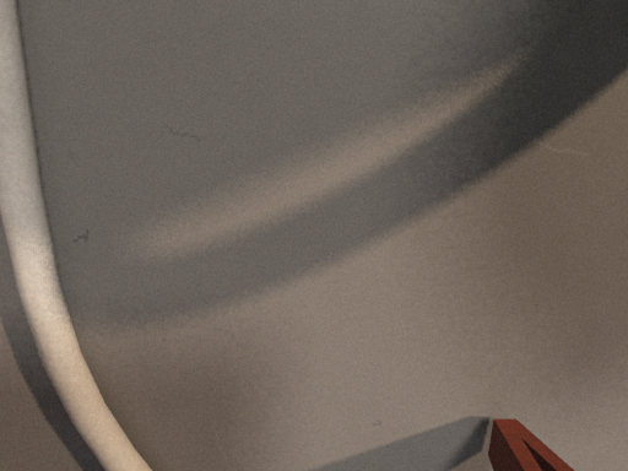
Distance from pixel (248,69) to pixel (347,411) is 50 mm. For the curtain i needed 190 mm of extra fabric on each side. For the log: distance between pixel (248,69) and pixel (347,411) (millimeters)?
50

